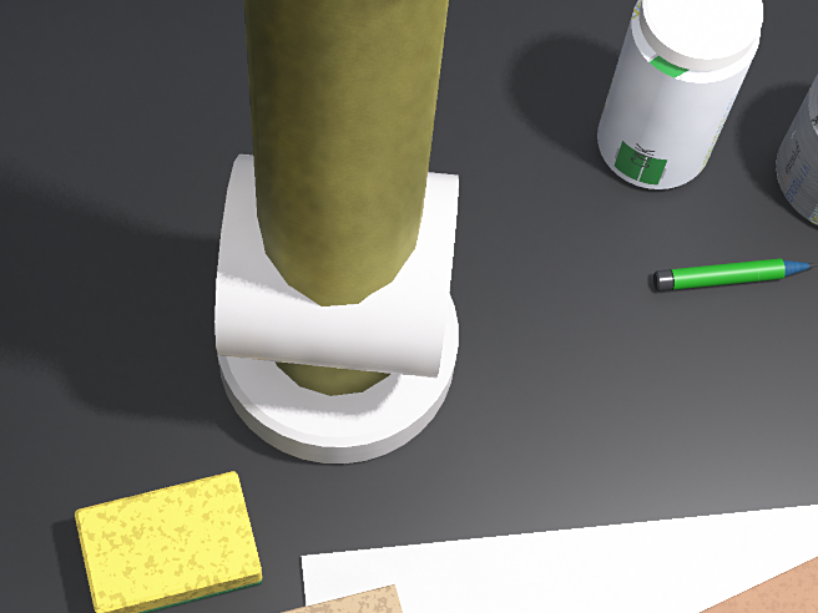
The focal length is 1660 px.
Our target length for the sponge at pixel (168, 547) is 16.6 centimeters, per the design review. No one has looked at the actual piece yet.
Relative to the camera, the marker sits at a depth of 91.4 centimeters.
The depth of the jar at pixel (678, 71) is 83.4 centimeters.
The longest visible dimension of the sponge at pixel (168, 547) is 8.4 centimeters.
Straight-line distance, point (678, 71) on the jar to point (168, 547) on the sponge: 35.1 centimeters.
